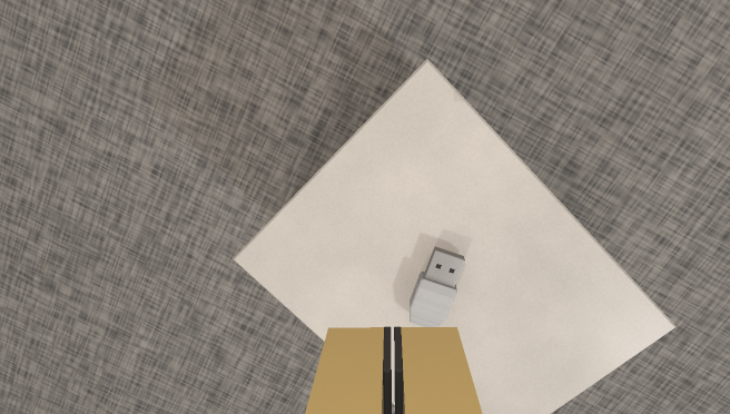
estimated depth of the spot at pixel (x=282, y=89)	23.2 centimetres.
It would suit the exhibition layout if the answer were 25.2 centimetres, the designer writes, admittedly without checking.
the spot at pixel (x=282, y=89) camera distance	23.2 centimetres.
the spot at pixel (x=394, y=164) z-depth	15.4 centimetres.
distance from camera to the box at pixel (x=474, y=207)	15.5 centimetres.
